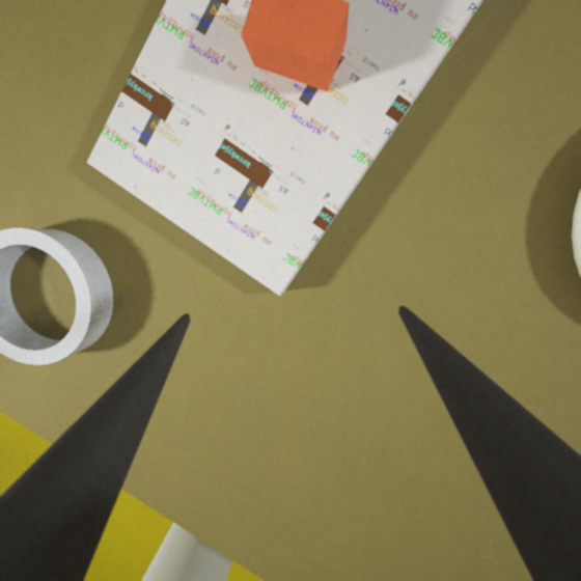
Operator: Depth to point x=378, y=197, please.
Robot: 21.7 cm
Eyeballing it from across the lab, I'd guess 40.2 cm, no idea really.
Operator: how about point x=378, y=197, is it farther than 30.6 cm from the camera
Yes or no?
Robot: no
